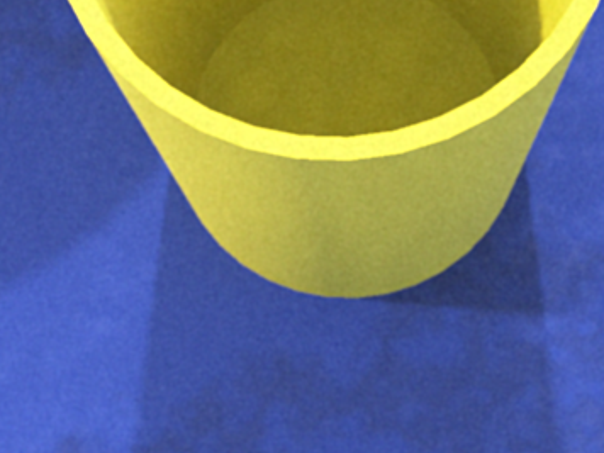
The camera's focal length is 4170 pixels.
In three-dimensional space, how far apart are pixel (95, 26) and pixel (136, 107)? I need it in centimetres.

2.7 centimeters

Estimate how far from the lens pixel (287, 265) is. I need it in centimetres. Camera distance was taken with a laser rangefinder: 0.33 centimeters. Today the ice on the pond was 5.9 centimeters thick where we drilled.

That 0.33 centimeters doesn't fit this picture. I'd estimate 63.3 centimeters.

